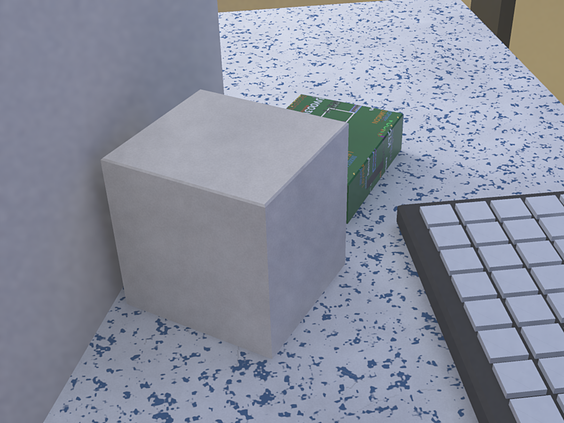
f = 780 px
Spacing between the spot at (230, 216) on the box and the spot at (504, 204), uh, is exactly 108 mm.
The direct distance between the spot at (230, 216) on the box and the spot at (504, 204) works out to 108 mm.
